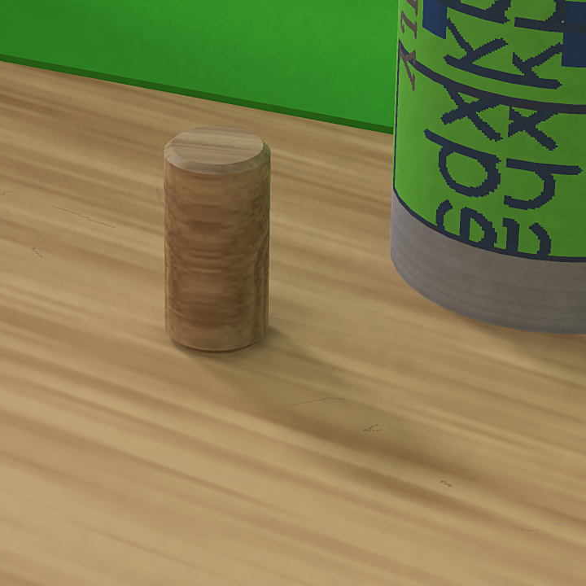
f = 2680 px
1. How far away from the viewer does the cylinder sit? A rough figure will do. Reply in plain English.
Around 48 centimetres.
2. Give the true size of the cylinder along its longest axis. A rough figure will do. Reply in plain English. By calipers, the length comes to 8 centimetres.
It's 8 centimetres, as stated.
